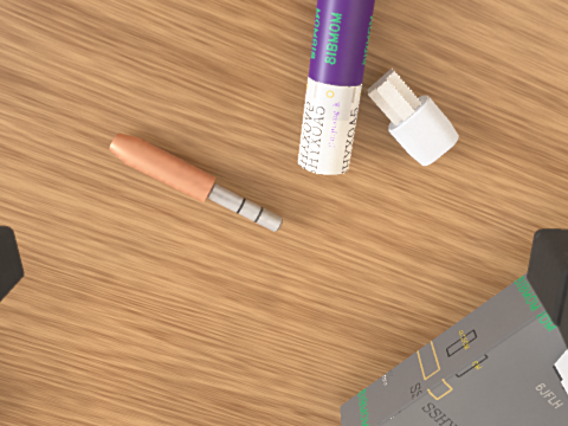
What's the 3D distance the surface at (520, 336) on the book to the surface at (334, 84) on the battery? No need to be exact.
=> About 12 centimetres
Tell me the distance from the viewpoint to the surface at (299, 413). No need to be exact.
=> About 27 centimetres
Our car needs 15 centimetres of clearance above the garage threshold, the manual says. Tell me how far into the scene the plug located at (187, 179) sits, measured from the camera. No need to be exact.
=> About 21 centimetres
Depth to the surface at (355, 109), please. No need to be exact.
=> About 19 centimetres
